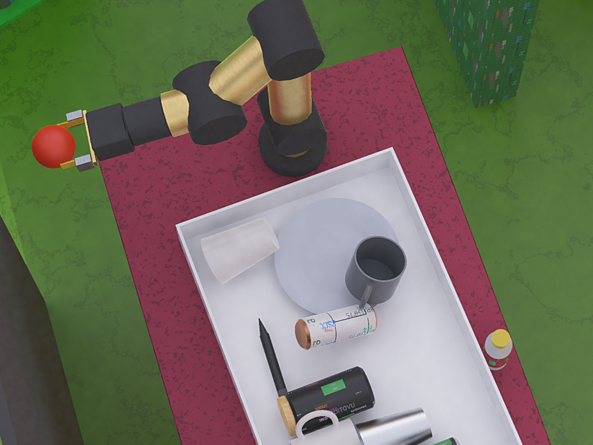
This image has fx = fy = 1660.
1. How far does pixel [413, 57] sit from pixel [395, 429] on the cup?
~1.41 meters
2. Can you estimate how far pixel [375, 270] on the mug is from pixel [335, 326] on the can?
~0.15 meters
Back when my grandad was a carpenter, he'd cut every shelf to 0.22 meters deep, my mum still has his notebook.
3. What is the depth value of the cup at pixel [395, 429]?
~2.71 meters
